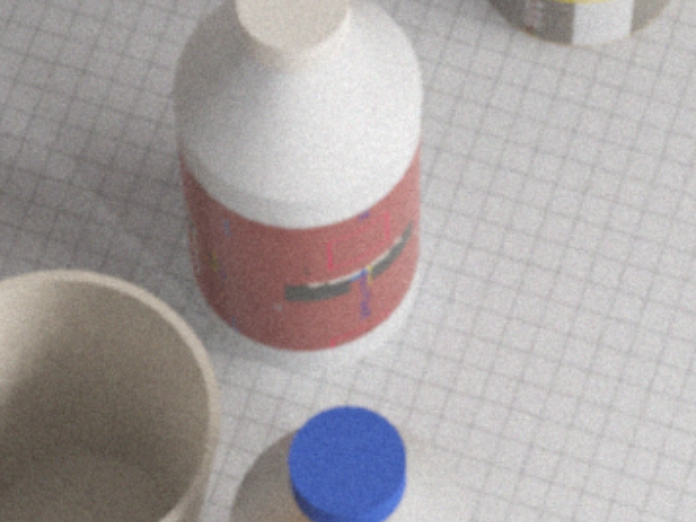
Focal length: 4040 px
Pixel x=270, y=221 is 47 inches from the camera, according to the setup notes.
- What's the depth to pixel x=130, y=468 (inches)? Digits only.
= 50.2
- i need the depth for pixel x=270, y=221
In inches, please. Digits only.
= 47
